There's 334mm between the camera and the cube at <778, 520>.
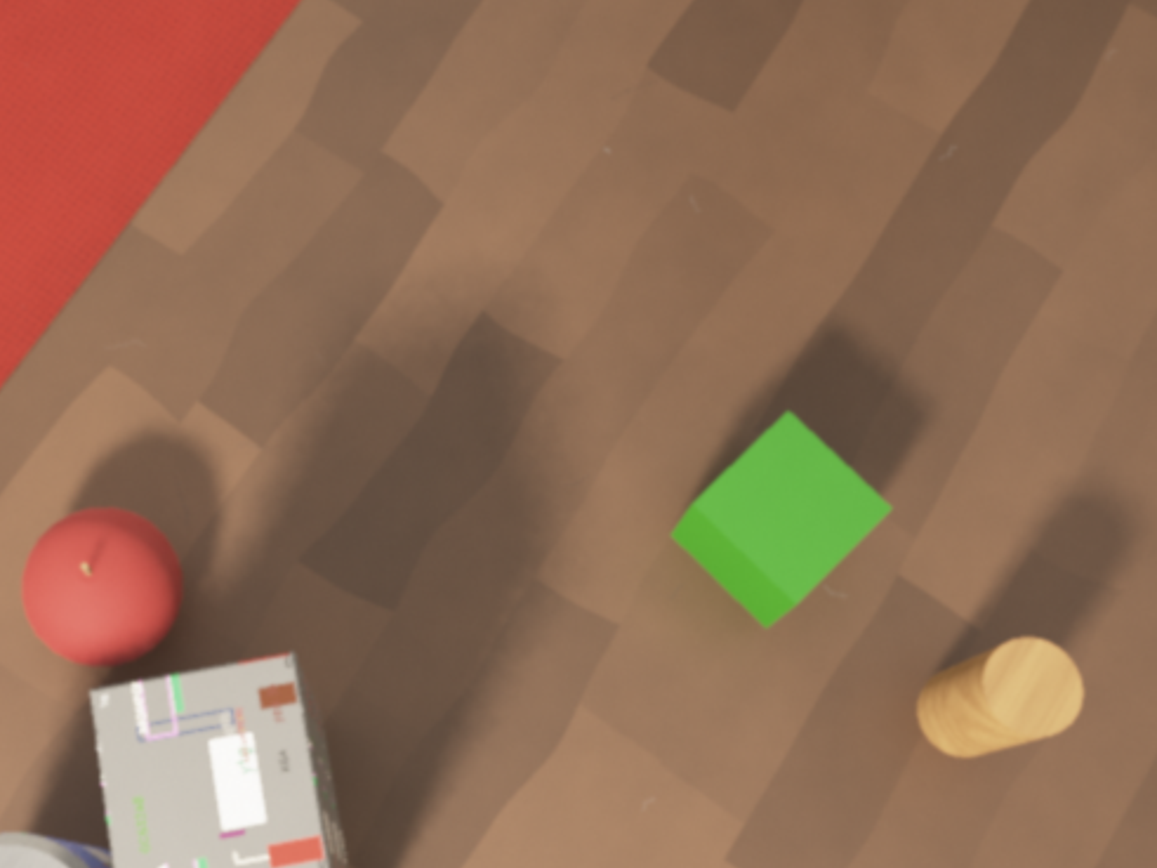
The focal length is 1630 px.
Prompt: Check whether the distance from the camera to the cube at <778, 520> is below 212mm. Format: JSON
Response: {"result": false}

